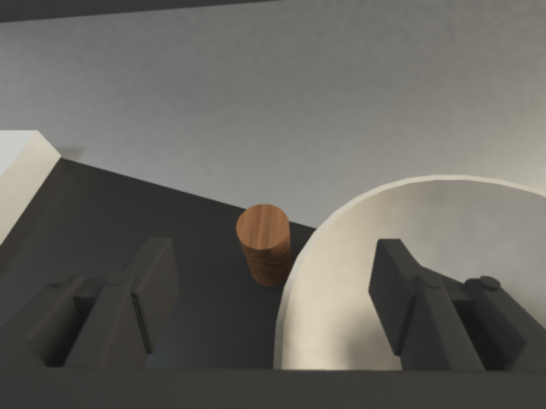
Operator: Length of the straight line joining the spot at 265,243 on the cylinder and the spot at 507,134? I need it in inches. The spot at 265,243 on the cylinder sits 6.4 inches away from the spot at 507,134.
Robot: 6.4 inches
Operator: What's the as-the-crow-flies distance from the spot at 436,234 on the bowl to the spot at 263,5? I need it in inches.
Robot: roughly 11.2 inches
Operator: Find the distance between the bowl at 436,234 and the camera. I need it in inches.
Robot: roughly 4.6 inches
